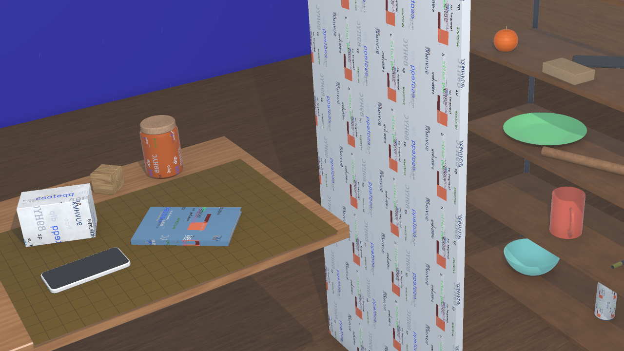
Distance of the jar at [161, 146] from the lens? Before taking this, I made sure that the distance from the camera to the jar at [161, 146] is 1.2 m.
1.2 m
